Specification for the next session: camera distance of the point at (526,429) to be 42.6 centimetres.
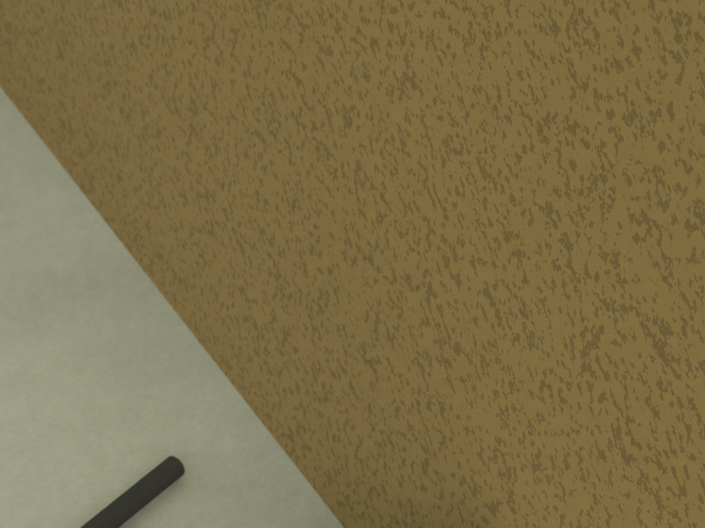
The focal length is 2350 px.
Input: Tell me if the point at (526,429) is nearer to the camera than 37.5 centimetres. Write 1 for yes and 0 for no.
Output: 1
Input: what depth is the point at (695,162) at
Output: 24.9 centimetres
